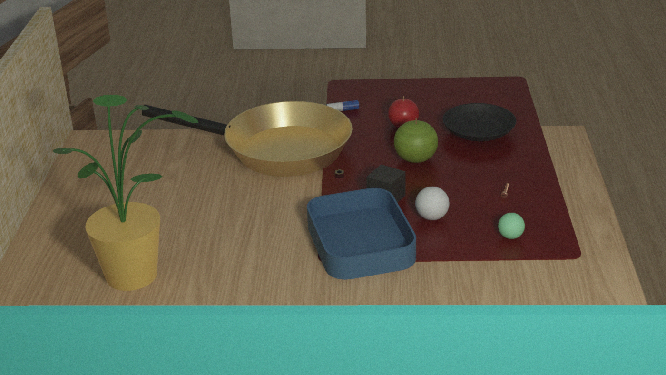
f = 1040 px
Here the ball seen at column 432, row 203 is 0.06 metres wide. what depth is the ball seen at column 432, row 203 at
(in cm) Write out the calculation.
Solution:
Real size ≈ 6.0 cm (from the question)
Endpoints: (415, 203), (448, 203)
Size in the image = 448 − 415 = 33 px
Depth = focal length × real size / size in the image = 1040 × 6.0 / 33 = 189.1 cm
